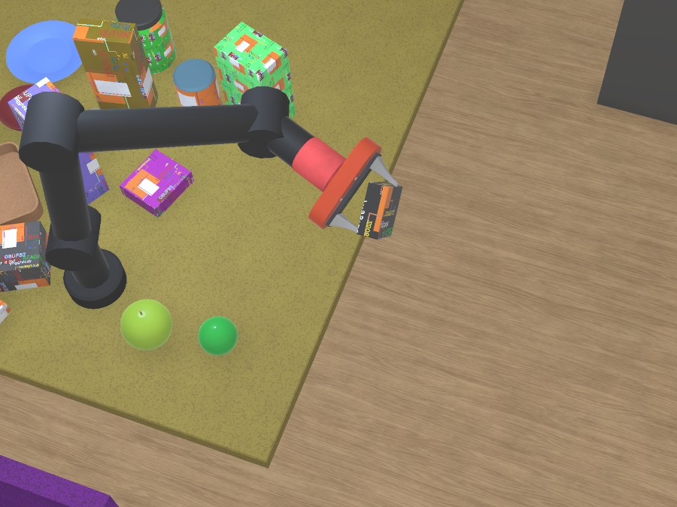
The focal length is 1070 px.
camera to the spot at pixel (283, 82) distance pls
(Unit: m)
1.68 metres.
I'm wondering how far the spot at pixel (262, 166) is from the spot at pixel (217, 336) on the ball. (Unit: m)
0.33 metres.
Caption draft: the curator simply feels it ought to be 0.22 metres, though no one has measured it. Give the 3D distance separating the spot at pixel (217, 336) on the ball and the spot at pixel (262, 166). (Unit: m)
0.33 metres.
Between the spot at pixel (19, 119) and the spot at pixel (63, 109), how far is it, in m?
0.3 metres.
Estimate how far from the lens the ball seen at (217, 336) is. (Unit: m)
1.52 metres.
